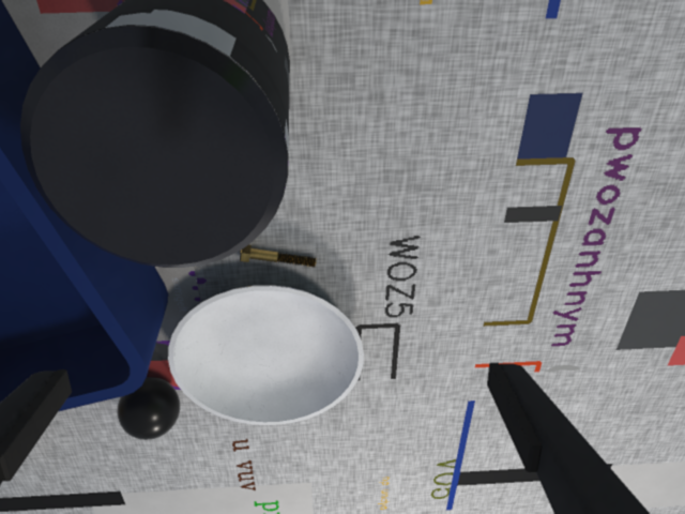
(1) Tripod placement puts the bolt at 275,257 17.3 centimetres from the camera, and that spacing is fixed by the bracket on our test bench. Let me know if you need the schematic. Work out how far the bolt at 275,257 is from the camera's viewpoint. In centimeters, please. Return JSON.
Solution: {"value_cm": 17.3}
